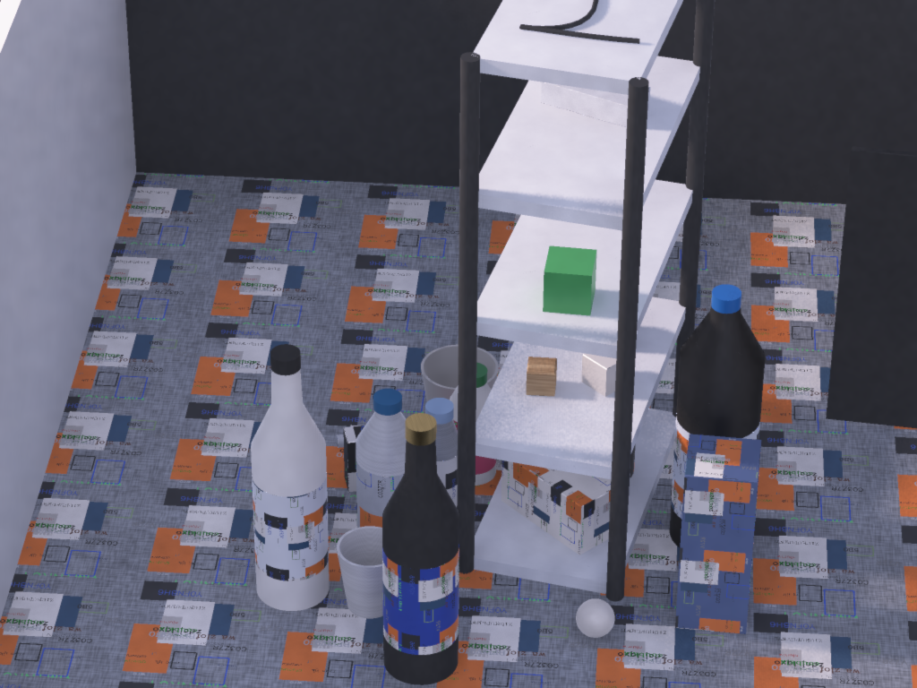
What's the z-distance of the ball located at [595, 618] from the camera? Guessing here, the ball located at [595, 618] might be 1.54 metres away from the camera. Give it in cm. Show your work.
Actual span ≈ 3.8 cm
Edge pixels: (581, 604), (608, 631)
Span in pixels = √((608 - 581)² + (631 - 604)²) = 38 px
Focal length ≈ 3060 px
Distance = focal length · actual span / span in pixels = 3060 · 3.8 / 38 = 306.0 cm
